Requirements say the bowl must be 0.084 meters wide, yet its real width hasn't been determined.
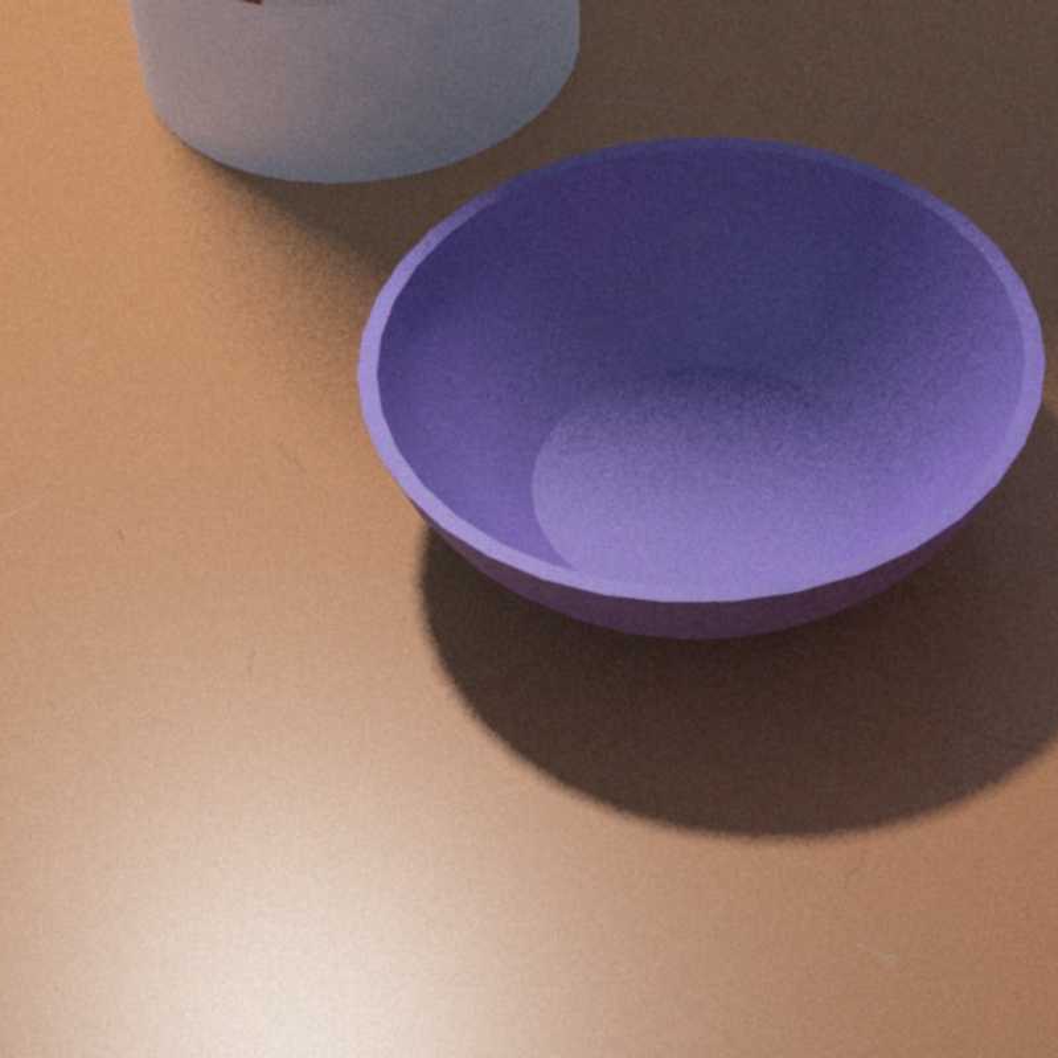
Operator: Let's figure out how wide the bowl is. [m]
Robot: about 0.105 meters
